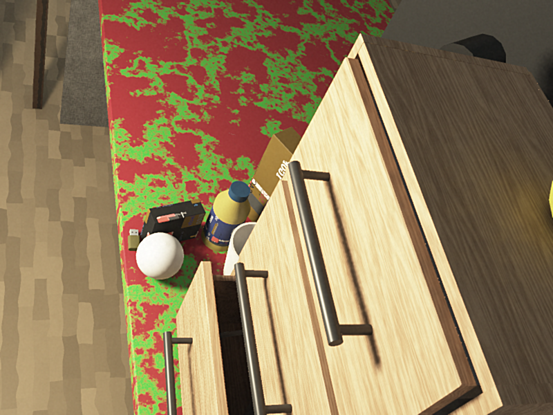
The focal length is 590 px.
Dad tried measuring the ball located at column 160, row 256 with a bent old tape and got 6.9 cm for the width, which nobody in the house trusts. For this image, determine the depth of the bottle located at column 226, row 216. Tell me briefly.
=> 86.6 cm.
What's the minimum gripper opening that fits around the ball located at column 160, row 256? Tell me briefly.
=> 6.5 cm, roughly.
